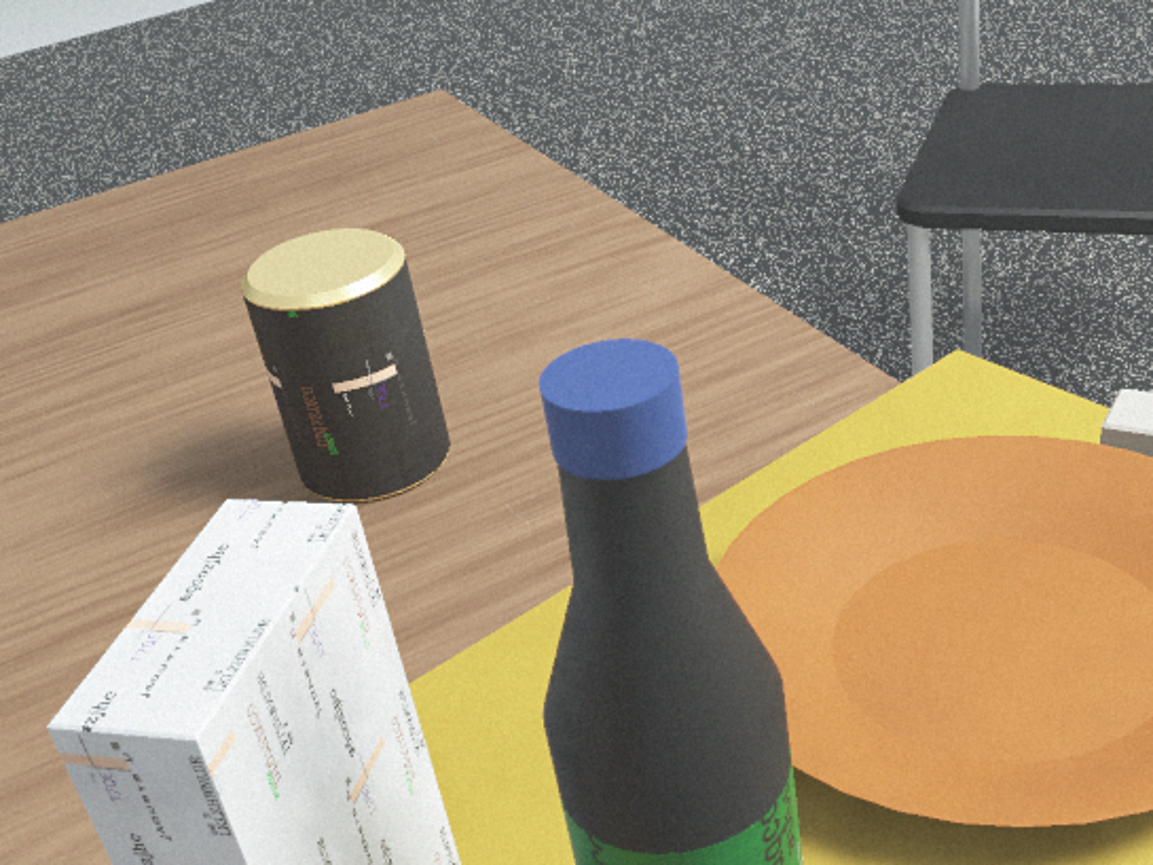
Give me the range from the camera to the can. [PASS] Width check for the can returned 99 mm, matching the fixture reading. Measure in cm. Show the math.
Physical size ≈ 9.9 cm (as stated)
Edge pixels: (271, 385), (425, 347)
Apparent size = √((425 - 271)² + (385 - 347)²) = 159 px
Focal length ≈ 1550 px
Distance = focal length · physical size / apparent size = 1550 · 9.9 / 159 = 96.5 cm
